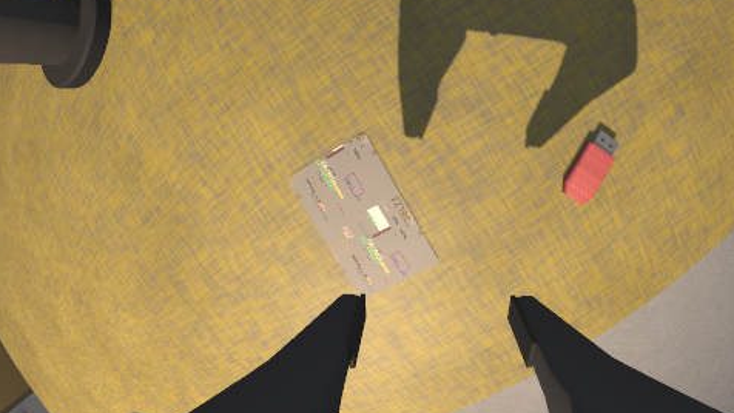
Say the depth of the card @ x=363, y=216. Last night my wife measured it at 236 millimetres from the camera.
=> 236 millimetres
